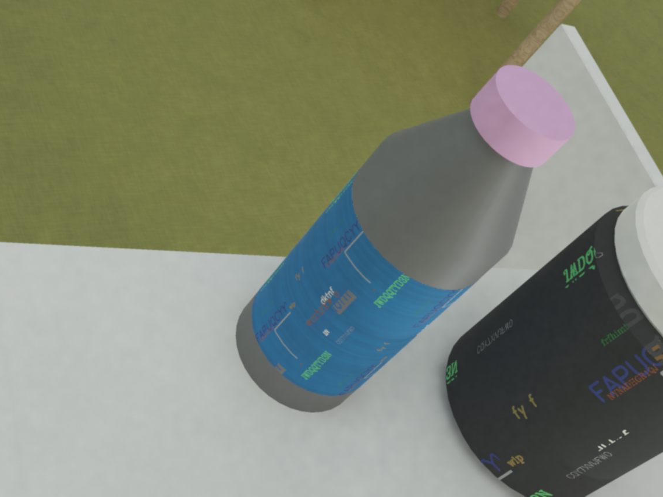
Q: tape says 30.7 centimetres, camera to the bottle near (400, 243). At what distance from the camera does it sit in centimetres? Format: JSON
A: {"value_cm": 30.7}
